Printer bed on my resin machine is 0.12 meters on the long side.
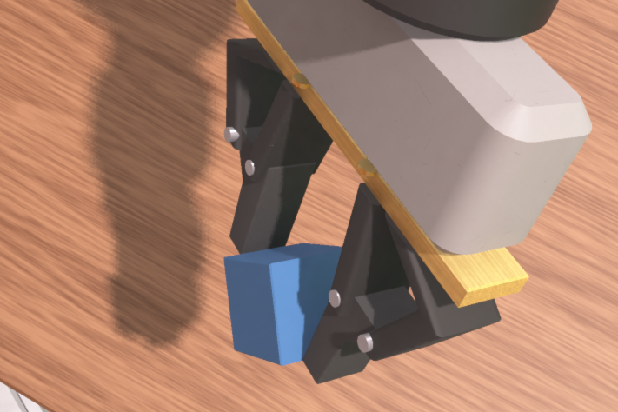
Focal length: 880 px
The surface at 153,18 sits 0.556 meters from the camera.
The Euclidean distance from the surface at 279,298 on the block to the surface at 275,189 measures 0.033 meters.
